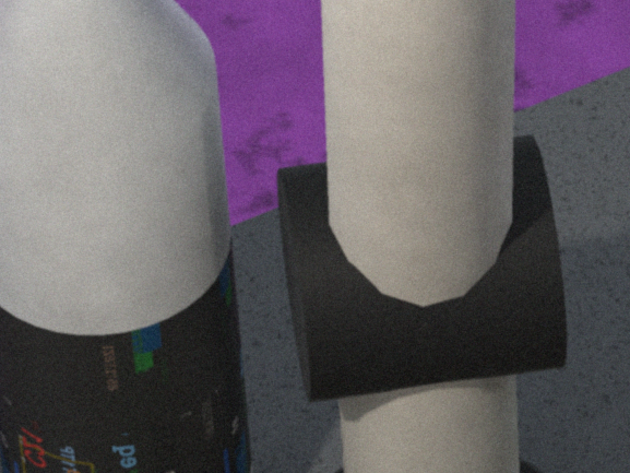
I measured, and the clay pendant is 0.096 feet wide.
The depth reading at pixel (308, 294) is 5.6 feet.
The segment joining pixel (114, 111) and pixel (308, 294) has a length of 0.3 feet.
